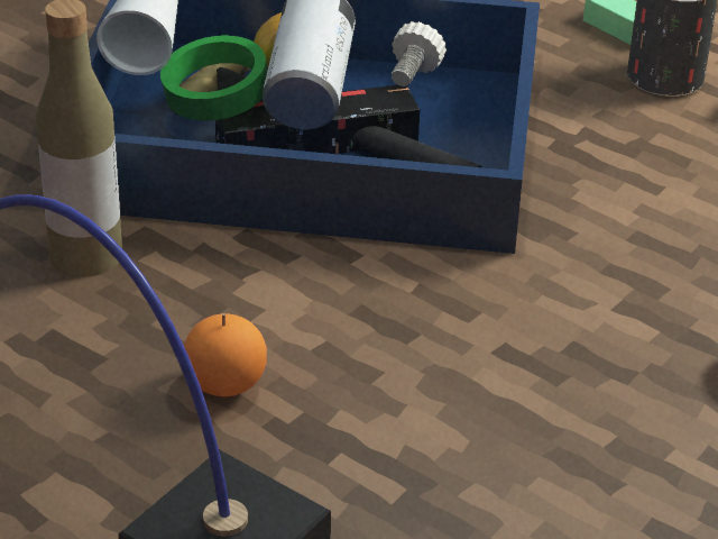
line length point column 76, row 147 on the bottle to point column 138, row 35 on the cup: 29 cm.
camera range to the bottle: 137 cm.
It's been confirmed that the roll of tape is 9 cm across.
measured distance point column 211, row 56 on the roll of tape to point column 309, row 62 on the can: 15 cm.
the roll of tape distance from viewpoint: 157 cm.
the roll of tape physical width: 9 cm.
